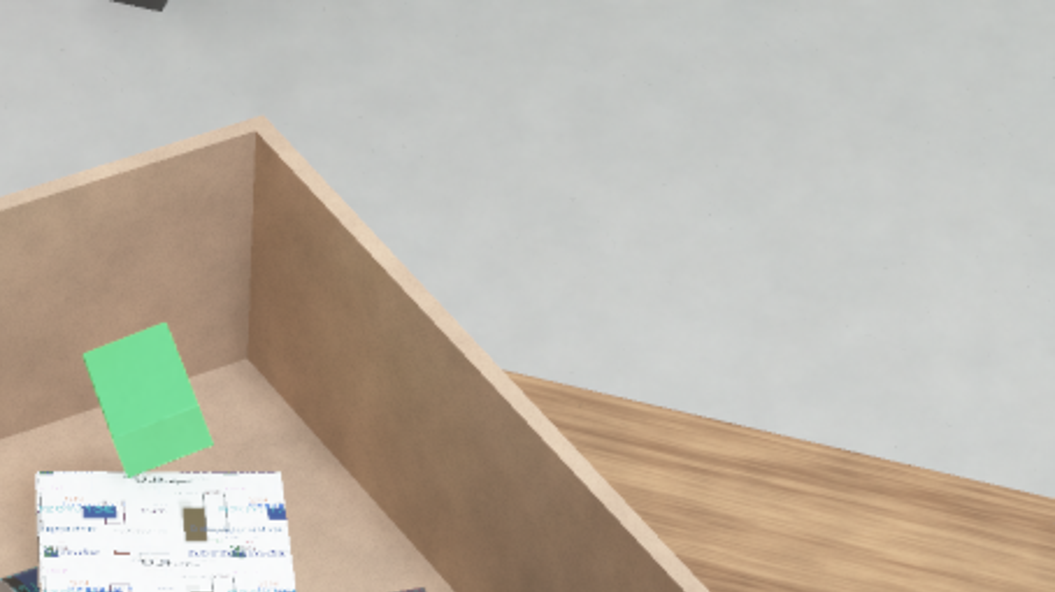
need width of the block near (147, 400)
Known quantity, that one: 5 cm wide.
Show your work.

Physical size ~ 5.0 cm (your figure)
No estimate is needed, so the answer is 5.0 cm.
